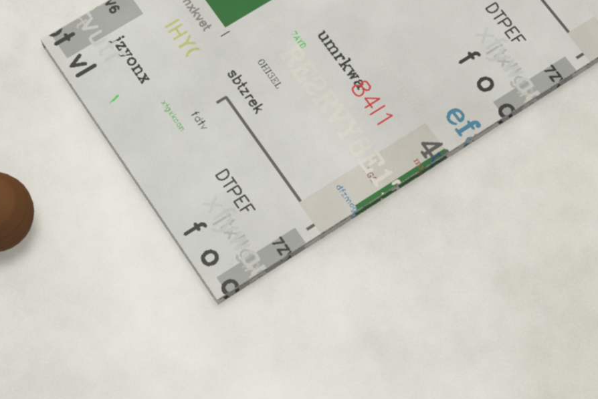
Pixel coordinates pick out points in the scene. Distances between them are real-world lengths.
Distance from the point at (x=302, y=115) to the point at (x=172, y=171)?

72 millimetres

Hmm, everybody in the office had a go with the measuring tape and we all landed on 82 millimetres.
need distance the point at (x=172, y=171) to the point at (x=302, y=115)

82 millimetres

